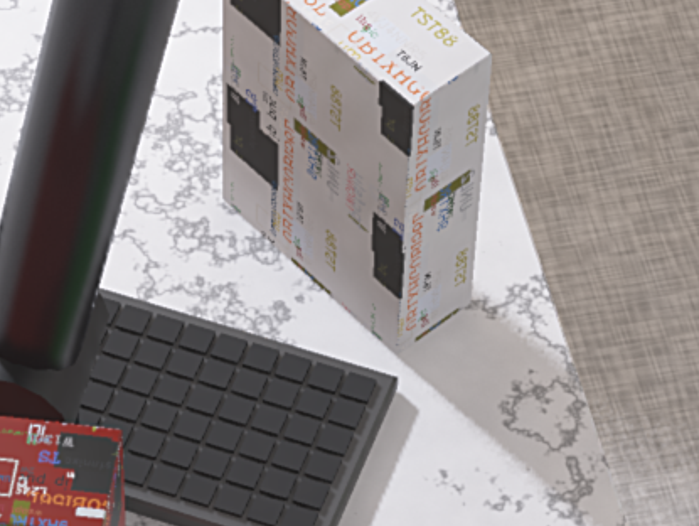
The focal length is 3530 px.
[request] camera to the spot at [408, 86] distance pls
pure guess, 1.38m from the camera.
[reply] I'd say 1.82m.
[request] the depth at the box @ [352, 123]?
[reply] I'd estimate 1.87m.
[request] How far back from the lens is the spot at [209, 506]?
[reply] 1.9m.
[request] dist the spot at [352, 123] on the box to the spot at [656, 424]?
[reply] About 1.1m.
